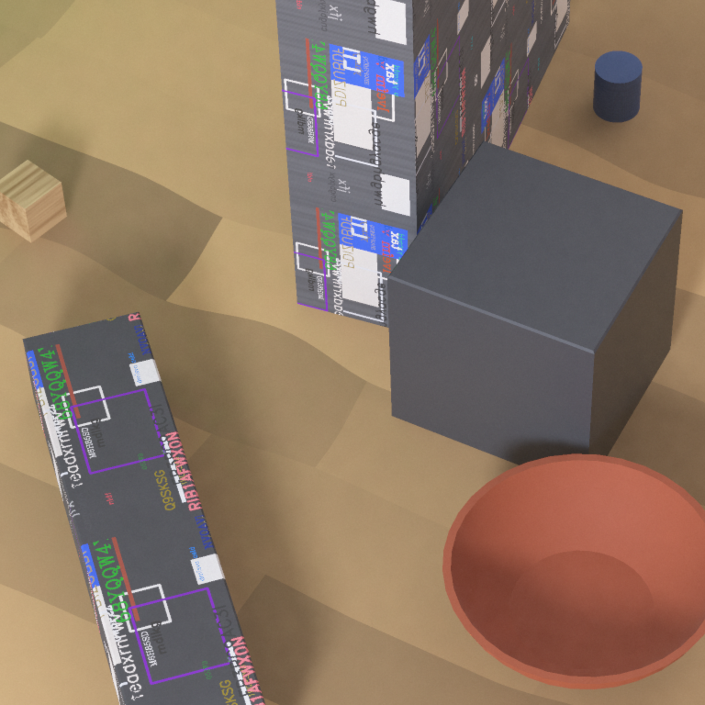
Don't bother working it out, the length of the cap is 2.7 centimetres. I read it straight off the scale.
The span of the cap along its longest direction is 2.7 centimetres.
